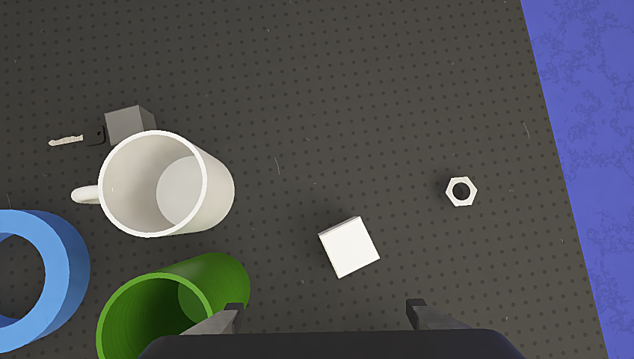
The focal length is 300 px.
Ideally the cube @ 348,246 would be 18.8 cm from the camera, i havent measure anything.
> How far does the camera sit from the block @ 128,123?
26.1 cm
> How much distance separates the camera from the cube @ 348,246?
24.5 cm
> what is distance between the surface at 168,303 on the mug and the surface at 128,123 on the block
15.5 cm
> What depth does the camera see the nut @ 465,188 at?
28.5 cm
